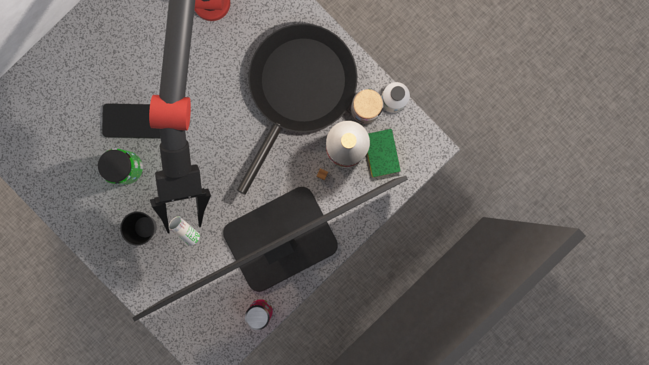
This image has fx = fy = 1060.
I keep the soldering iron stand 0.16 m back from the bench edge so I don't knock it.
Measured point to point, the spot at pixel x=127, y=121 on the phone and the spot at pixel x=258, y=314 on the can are 0.53 m apart.
